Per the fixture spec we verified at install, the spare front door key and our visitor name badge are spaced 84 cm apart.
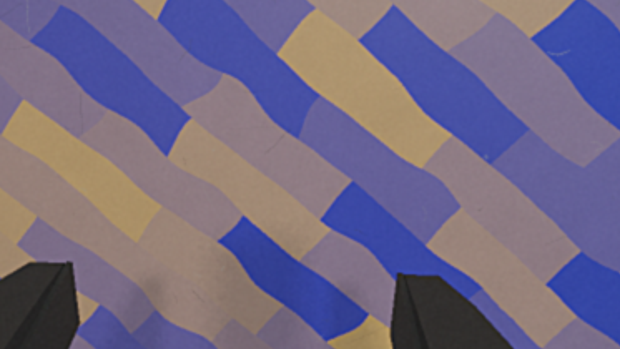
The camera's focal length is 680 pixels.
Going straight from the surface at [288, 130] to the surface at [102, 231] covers 10.7 cm.
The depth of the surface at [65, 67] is 29.9 cm.
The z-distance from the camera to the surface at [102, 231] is 32.7 cm.
